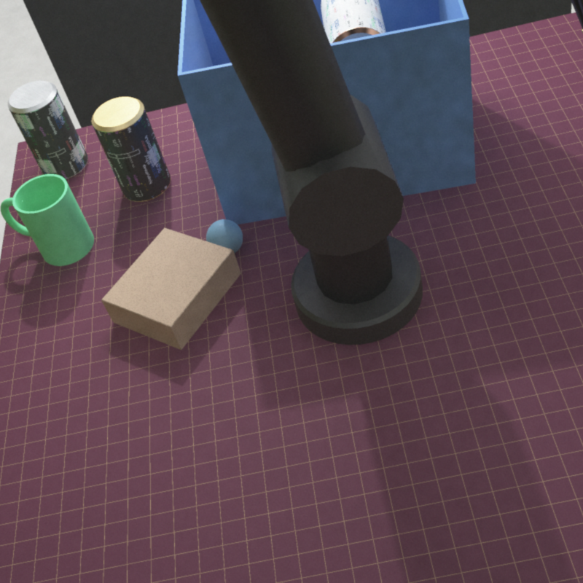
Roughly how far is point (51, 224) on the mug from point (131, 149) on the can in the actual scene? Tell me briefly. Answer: Roughly 13 cm.
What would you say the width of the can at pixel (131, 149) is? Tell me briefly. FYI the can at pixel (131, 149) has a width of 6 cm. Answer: From what you told me, 6 cm.
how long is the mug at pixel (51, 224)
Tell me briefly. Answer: 10 cm end to end.
